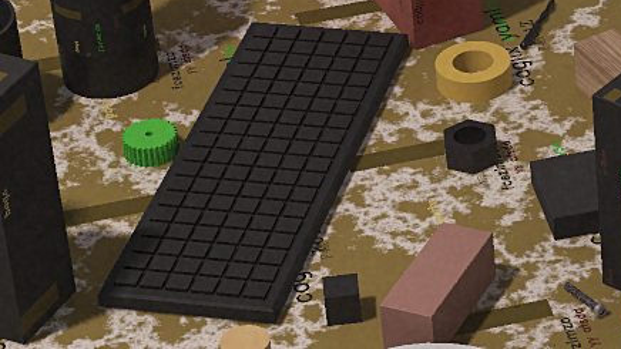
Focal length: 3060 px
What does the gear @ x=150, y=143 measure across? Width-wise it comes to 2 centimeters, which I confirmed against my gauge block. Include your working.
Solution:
Physical size = 2.0 cm (given)
So the width is 2.0 cm.
